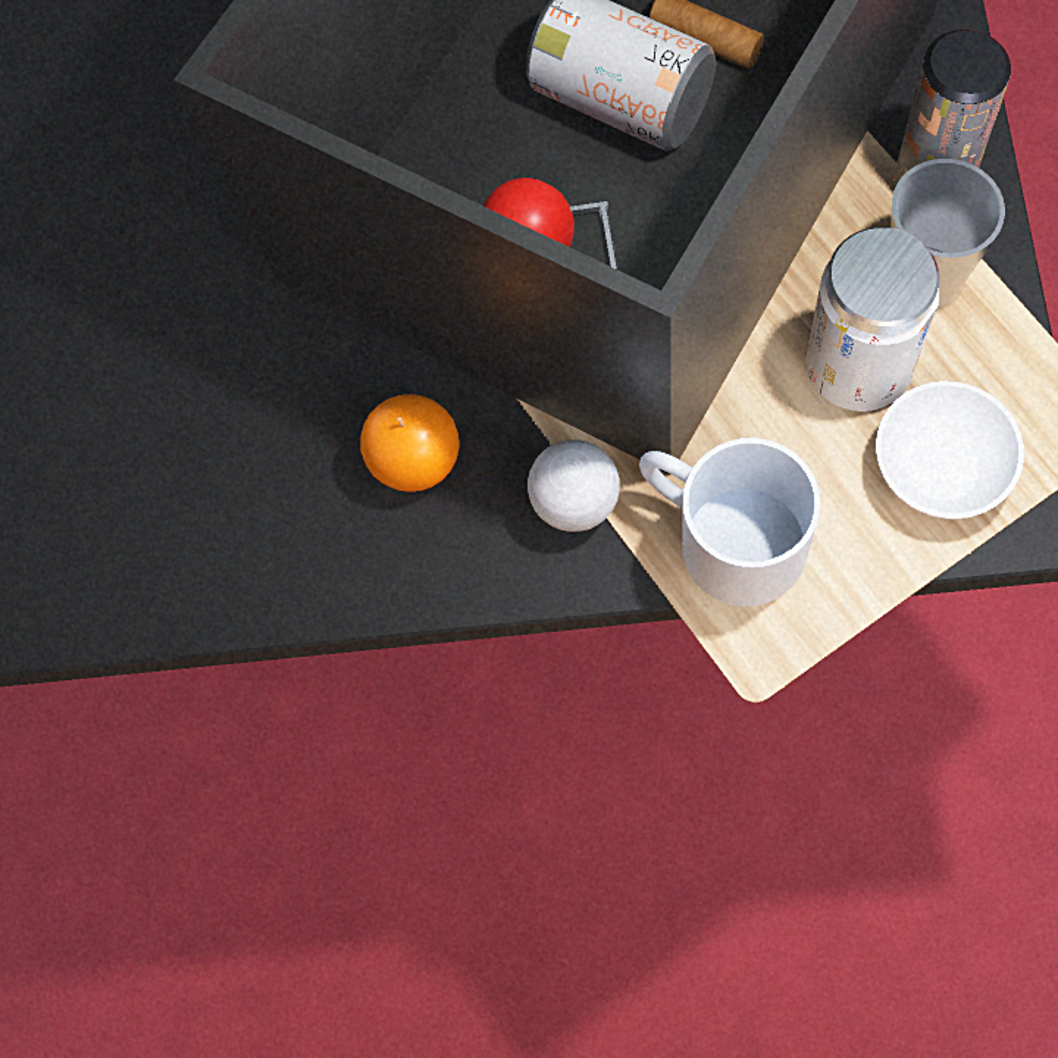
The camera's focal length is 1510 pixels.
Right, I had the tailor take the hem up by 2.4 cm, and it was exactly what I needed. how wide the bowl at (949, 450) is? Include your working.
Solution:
Distance from the camera ~ 94.7 cm
Edges: (877, 450), (1023, 450)
Apparent size = 1023 - 877 = 146 px
Actual size = distance from the camera * apparent size / focal length = 94.7 * 146 / 1510 = 9.2 cm
